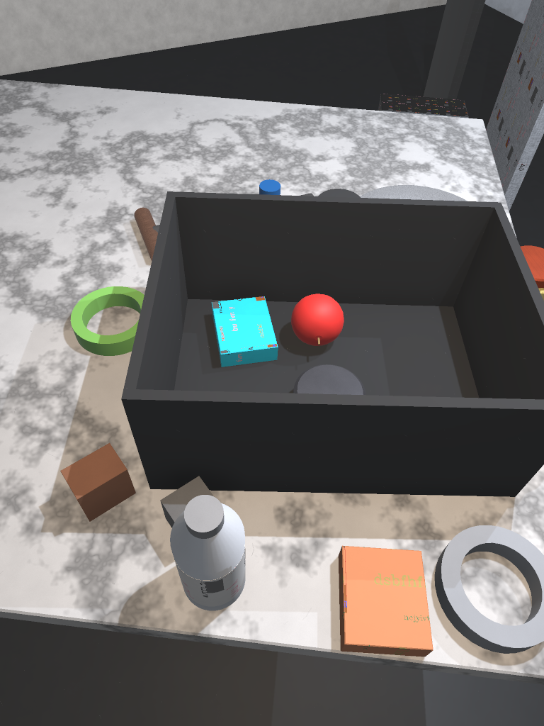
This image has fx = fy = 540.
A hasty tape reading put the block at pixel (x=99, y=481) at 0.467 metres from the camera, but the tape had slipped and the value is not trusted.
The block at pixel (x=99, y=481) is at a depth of 0.531 metres.
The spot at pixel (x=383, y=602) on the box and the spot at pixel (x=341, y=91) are 2.996 metres apart.
